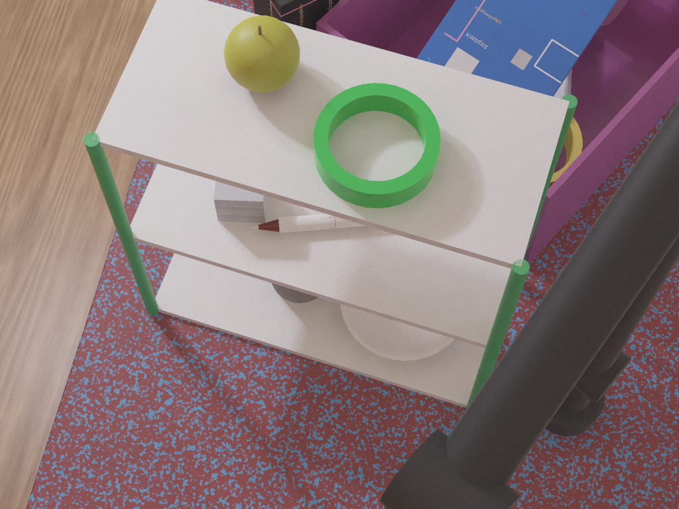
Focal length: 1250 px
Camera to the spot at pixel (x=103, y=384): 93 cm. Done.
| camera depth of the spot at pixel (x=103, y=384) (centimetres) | 93 |
